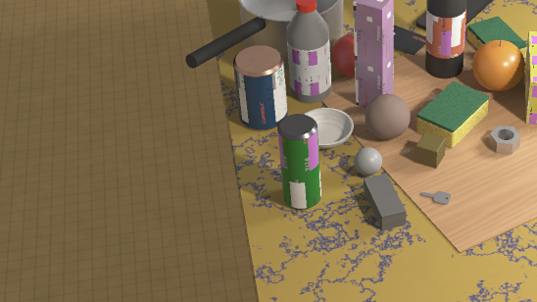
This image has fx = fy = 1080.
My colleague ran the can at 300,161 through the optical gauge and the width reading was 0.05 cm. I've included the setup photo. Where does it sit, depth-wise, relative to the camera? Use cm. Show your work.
0.05 cm can't be right, so I'll go by the picture.
Actual size ~ 5.2 cm
Endpoints: (280, 163), (319, 159)
Size in pixels = sqrt((319 - 280)**2 + (163 - 159)**2) = 39 px
Depth = focal length * actual size / size in pixels = 1080 * 5.2 / 39 = 144.0 cm
